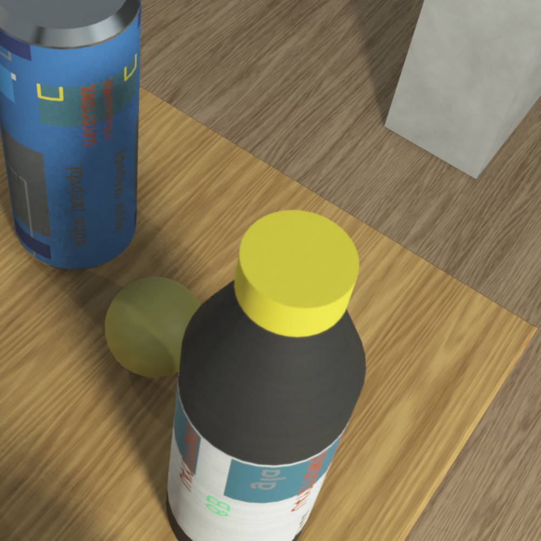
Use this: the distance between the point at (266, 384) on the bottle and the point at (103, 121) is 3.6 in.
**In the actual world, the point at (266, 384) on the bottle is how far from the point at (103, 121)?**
3.6 in

